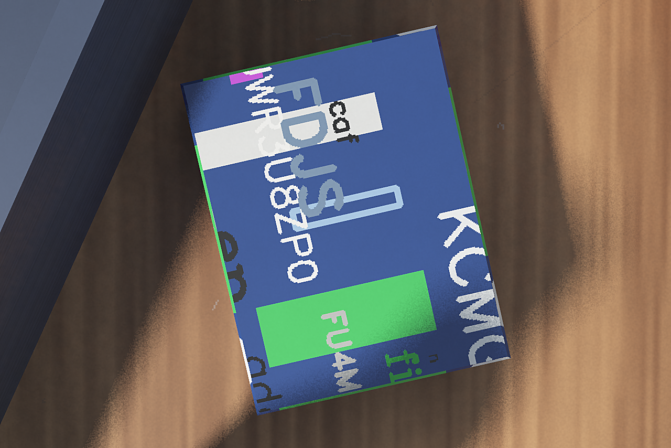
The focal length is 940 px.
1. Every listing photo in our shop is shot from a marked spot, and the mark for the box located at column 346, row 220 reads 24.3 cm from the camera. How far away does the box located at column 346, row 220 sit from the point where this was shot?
From what you told me, 24.3 cm.
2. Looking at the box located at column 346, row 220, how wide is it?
6.8 cm
